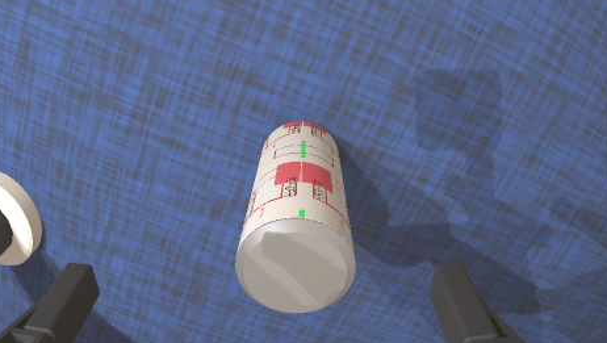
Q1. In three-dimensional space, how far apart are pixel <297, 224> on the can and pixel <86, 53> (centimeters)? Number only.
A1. 20.8

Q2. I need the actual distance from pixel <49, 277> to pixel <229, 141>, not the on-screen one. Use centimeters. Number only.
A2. 23.3

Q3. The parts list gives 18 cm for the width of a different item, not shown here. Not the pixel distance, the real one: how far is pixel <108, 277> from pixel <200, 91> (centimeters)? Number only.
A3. 19.5

